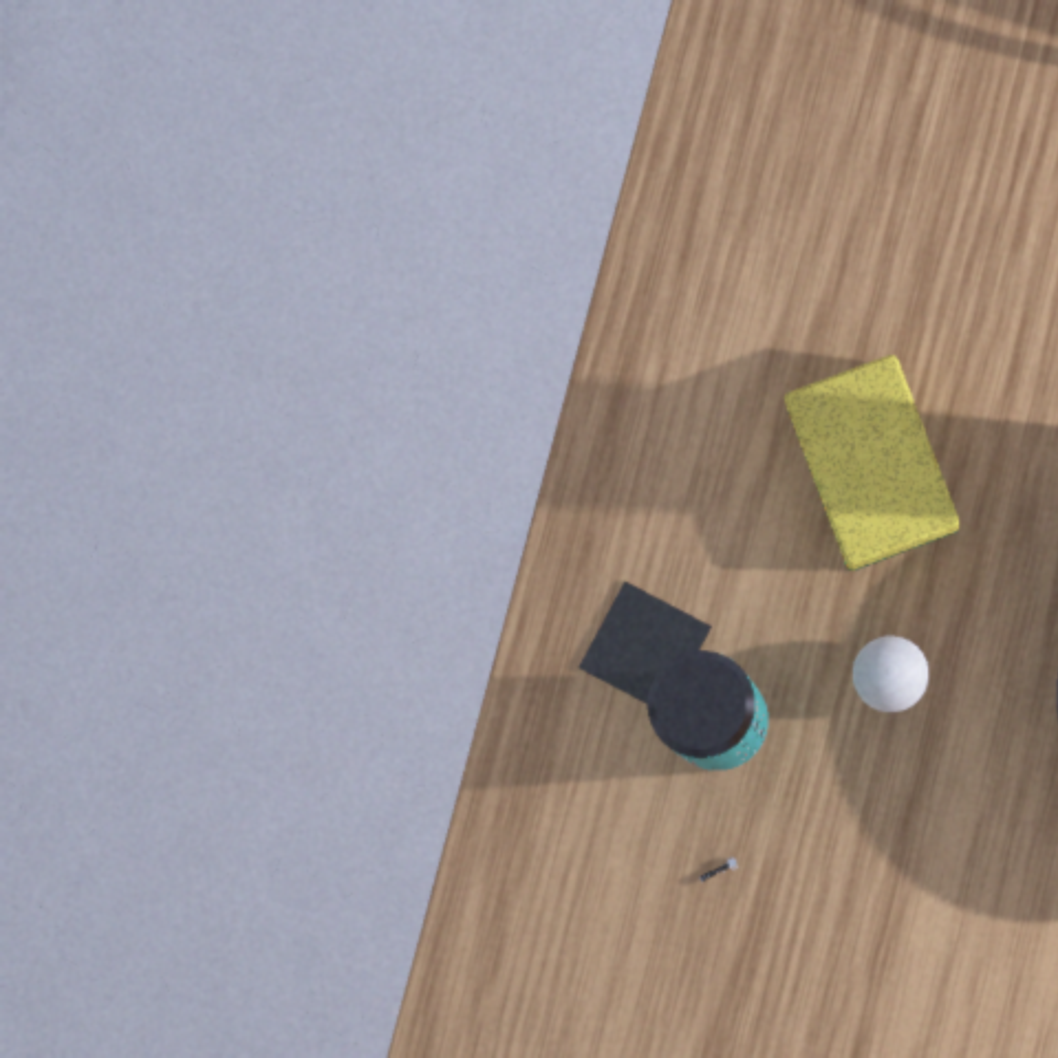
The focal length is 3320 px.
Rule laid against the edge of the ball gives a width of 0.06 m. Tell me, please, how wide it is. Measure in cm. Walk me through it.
Physical size ≈ 6.0 cm (given)
There's nothing to calculate: the width is 6.0 cm.
